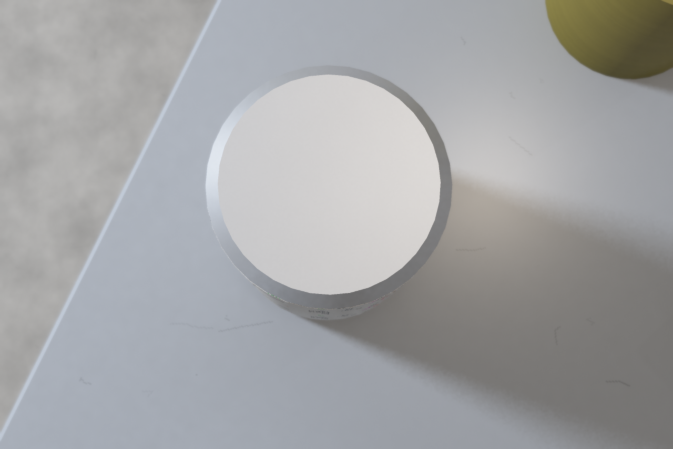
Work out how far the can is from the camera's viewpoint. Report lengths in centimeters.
around 30.7 cm
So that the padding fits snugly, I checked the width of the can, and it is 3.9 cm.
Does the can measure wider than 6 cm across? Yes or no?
no
